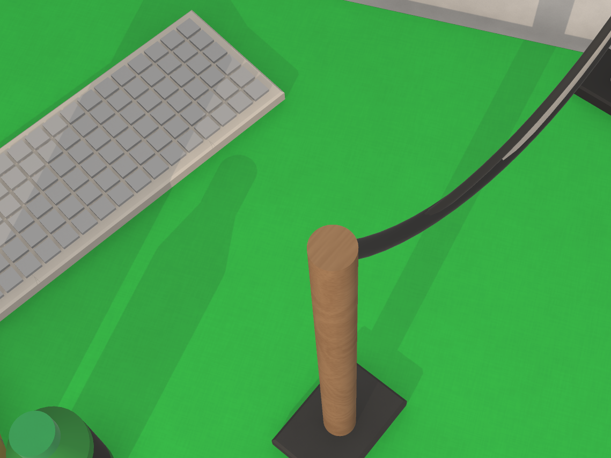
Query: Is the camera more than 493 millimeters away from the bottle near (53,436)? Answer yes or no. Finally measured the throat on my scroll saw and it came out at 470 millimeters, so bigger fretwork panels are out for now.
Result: Yes
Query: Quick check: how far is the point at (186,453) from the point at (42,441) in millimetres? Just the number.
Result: 140
